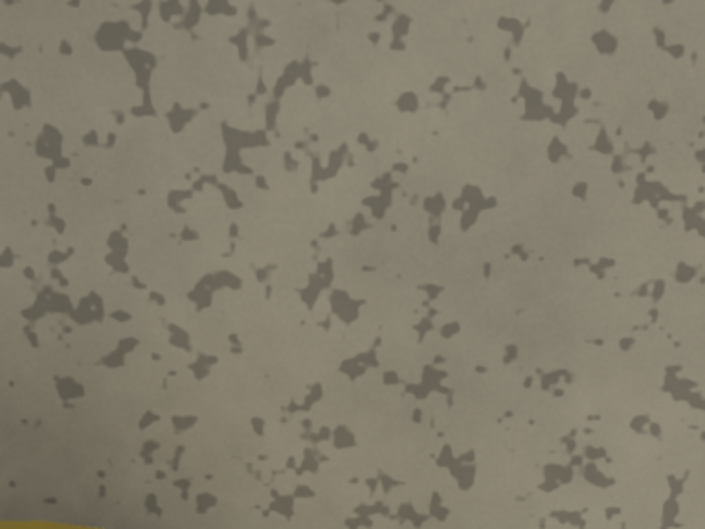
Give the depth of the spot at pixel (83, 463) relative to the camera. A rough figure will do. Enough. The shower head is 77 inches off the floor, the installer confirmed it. Around 7 inches
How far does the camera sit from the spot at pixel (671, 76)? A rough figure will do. Around 6 inches
